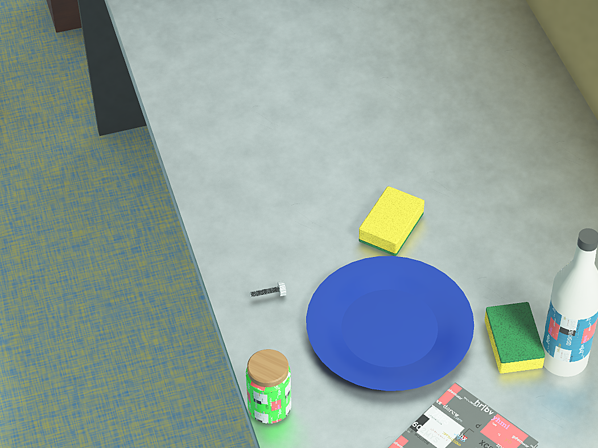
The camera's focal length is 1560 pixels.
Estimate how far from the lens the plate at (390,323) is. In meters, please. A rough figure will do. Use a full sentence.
The z-distance from the camera to the plate at (390,323) is 2.5 m.
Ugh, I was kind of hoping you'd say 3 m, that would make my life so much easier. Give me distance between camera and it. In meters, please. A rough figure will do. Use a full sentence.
The plate at (390,323) is at a depth of 2.5 m.
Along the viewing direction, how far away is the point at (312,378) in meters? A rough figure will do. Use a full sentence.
The distance from the camera to the point at (312,378) is 2.5 m.
